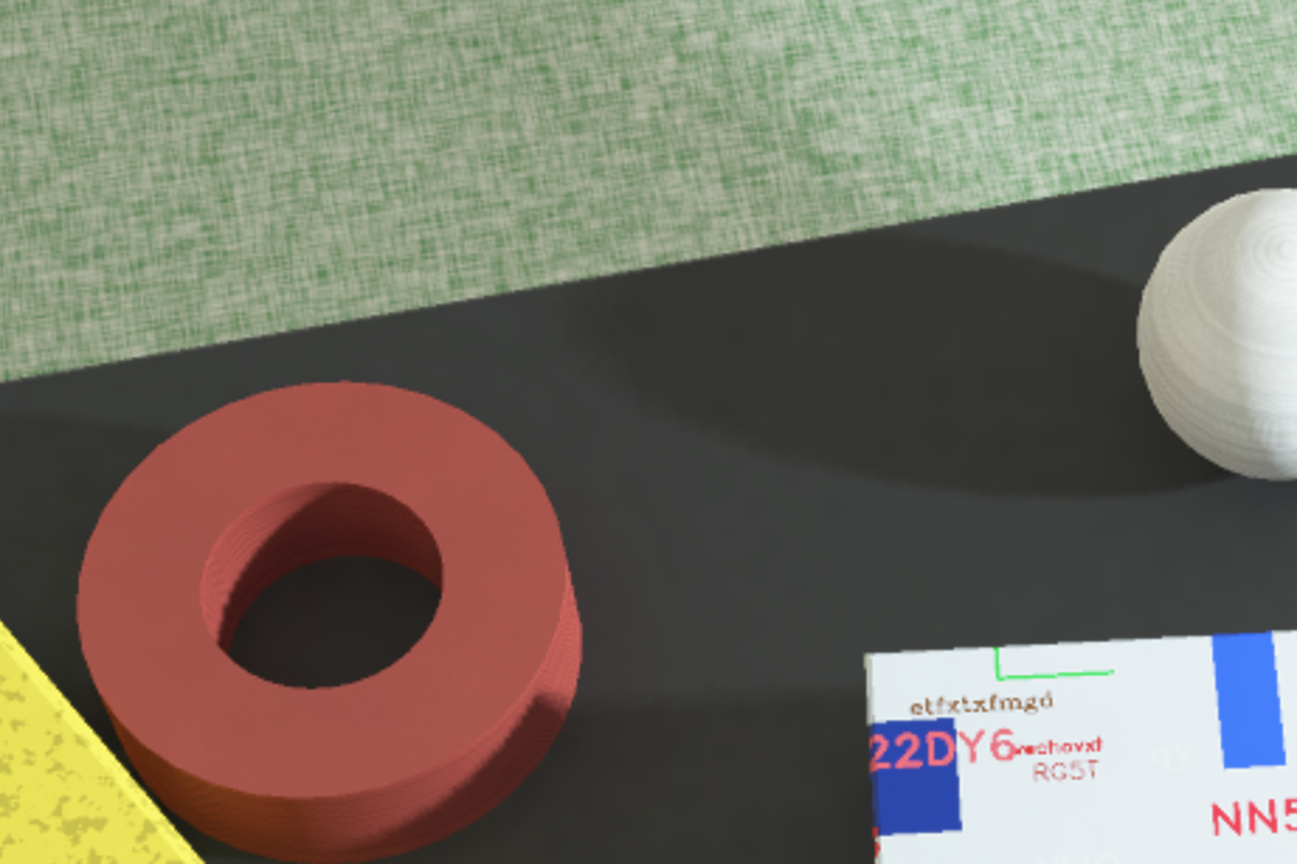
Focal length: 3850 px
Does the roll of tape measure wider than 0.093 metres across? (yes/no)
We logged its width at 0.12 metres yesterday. yes
